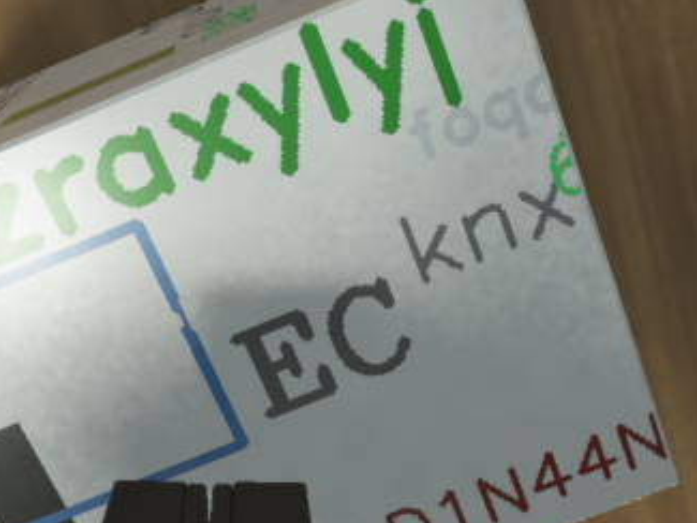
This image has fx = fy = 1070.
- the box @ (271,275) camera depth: 14.5 centimetres
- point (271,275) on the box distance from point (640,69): 12.3 centimetres
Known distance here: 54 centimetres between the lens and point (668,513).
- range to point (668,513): 54 centimetres
